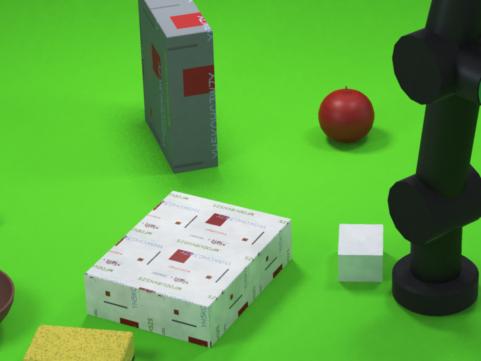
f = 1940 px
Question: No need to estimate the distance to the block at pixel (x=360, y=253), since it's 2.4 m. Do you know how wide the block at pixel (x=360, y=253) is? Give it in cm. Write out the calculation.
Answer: Distance from the camera = 240.0 cm, as given
Edges: (338, 252), (382, 253)
Span in pixels = √((382 - 338)² + (253 - 252)²) = 44 px
True span = distance from the camera × span in pixels / focal length = 240.0 × 44 / 1940 = 5.4 cm
